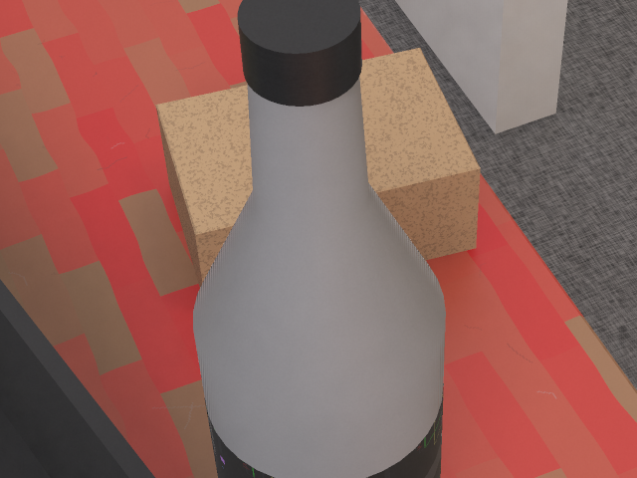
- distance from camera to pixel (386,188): 66 cm
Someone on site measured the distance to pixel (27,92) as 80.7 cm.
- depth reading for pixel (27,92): 80.7 cm
